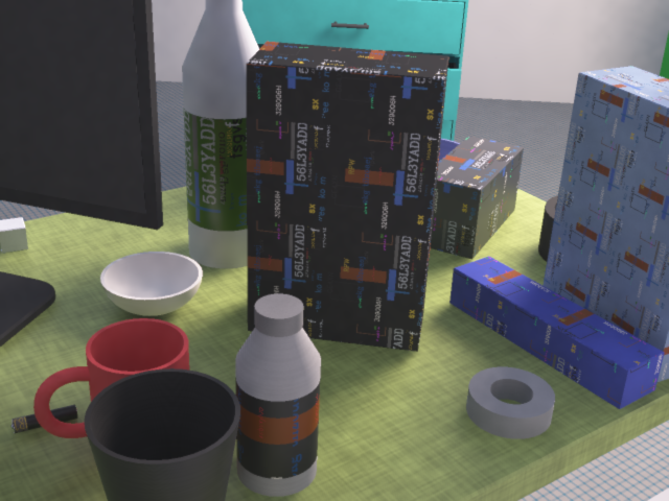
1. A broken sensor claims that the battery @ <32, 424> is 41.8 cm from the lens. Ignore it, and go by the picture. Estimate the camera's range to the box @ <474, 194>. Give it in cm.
Roughly 87.2 centimeters
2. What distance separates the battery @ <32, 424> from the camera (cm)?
Roughly 63.7 centimeters
